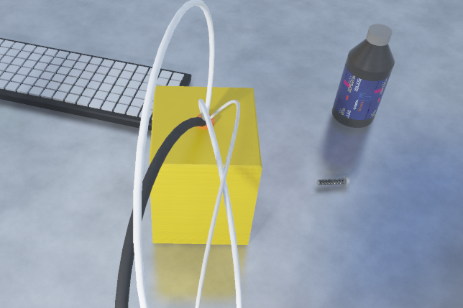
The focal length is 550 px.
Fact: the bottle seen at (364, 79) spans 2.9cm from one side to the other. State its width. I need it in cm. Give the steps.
Actual size = 2.9 cm, as given
No estimate is needed, so the answer is 2.9 cm.
